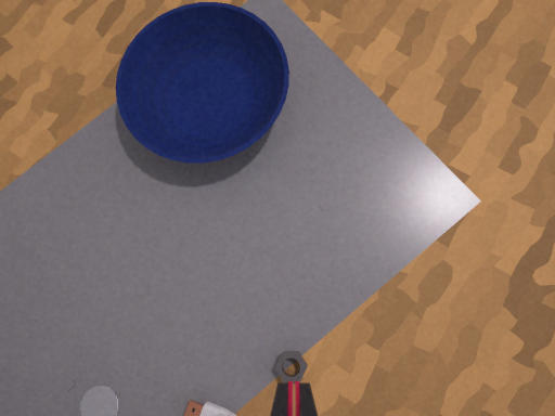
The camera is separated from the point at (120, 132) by 303 mm.
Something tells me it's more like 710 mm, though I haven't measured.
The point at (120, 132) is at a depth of 303 mm.
